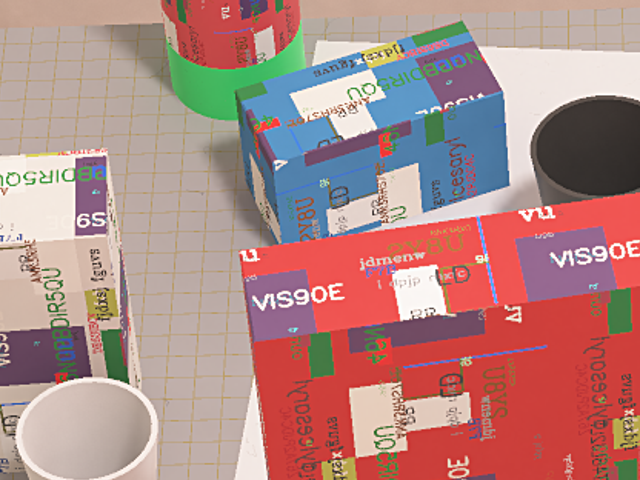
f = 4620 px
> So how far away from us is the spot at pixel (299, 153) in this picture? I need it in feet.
8
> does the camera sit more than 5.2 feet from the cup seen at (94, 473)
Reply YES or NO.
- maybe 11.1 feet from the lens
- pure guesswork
YES
